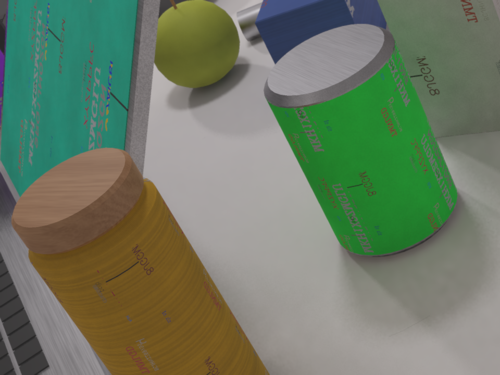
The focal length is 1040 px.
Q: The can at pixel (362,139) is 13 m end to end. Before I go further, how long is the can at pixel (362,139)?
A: Roughly 12.6 cm. The 13 m figure must have the wrong number or unit.
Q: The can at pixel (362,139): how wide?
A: 7.2 cm
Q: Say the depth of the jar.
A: 43.8 cm
